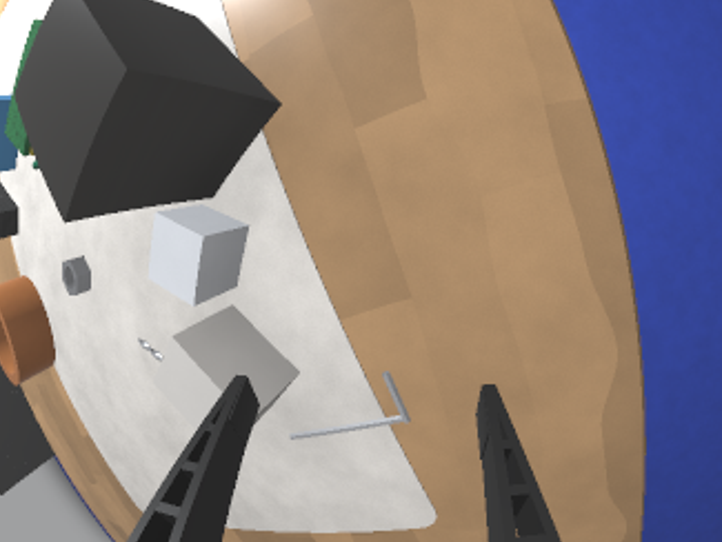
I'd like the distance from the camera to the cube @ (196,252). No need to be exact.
Approximately 0.15 metres
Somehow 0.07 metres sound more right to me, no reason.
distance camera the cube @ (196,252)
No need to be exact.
Approximately 0.15 metres
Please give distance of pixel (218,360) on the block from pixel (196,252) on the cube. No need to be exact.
Approximately 0.05 metres
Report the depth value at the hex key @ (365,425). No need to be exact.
Approximately 0.18 metres
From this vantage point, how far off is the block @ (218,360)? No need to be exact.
Approximately 0.16 metres
